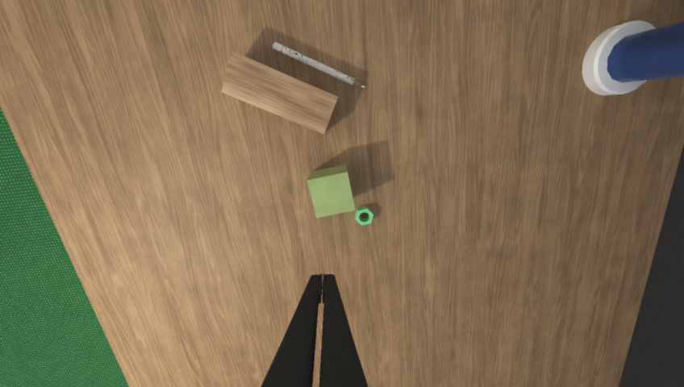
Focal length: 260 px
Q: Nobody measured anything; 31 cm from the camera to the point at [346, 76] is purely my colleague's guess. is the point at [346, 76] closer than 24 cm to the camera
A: No.
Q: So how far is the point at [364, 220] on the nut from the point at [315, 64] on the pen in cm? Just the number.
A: 23.7
